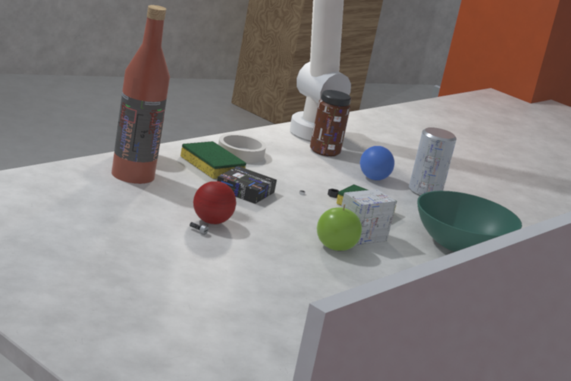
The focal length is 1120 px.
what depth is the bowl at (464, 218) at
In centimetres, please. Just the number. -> 199.7
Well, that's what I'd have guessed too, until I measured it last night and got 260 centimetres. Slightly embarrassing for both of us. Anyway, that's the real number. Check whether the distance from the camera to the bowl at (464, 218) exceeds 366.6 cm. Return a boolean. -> False
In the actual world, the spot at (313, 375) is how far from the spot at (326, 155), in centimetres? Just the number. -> 158.7
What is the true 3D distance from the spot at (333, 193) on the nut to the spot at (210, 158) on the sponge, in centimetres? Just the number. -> 30.2
